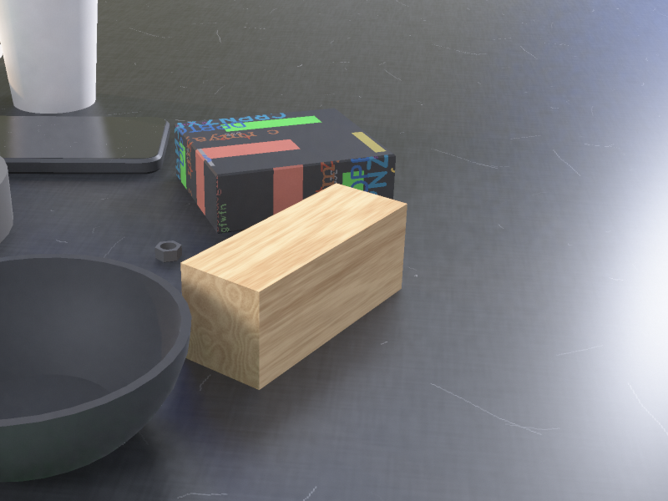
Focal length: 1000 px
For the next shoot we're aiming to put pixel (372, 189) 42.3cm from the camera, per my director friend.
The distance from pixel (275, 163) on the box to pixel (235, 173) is 2.1cm.
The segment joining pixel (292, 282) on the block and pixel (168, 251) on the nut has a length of 9.8cm.
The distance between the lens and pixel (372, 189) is 45.5cm.
